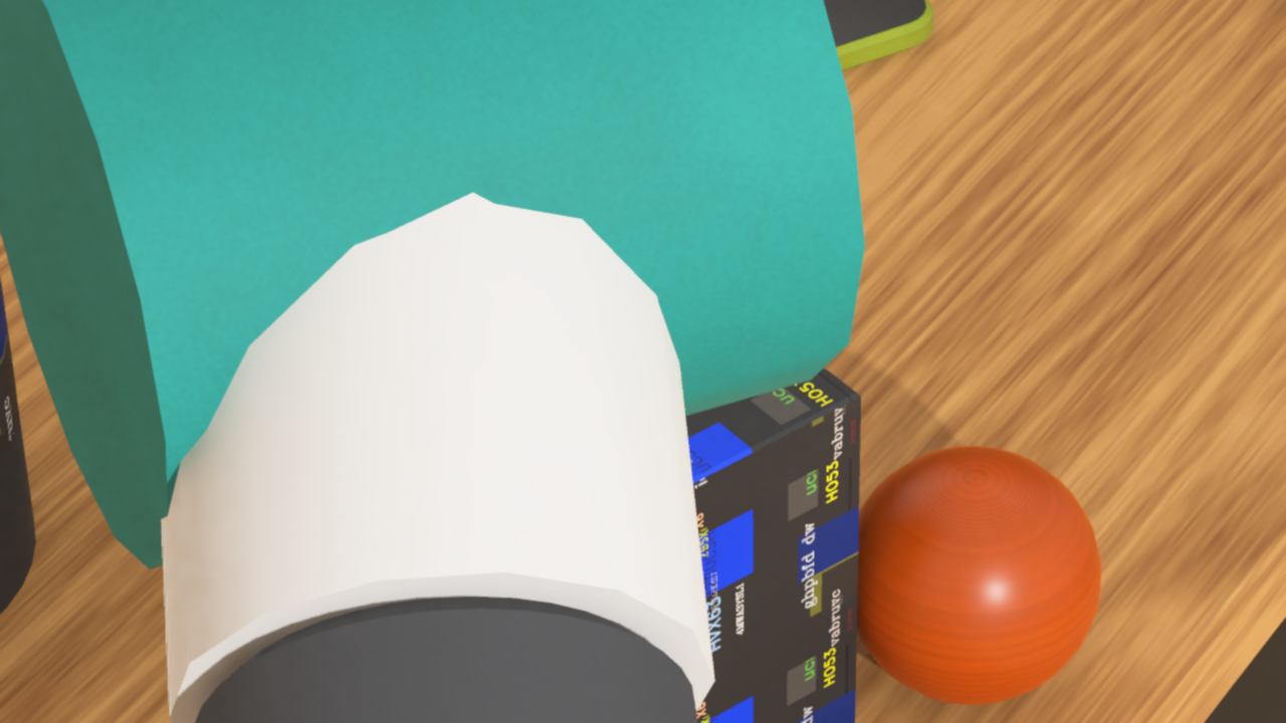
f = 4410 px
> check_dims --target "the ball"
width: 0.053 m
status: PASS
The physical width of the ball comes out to 0.053 m.
